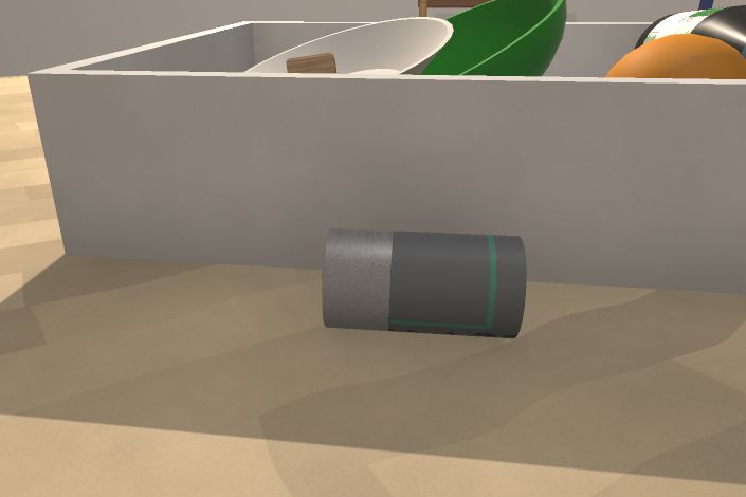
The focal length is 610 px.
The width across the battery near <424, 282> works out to 3.1 centimetres.
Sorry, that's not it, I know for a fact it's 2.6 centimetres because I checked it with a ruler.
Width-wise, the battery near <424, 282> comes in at 2.6 centimetres.
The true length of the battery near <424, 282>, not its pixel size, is 5 centimetres.
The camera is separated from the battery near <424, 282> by 15.2 centimetres.
